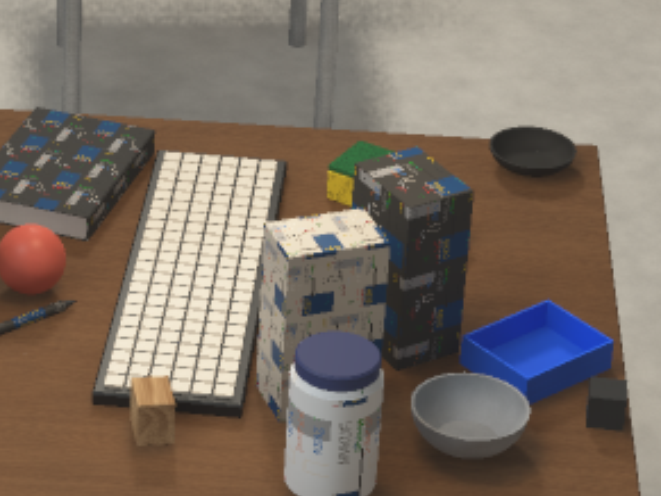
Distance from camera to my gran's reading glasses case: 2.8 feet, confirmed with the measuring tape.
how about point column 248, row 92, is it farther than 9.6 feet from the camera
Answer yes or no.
yes
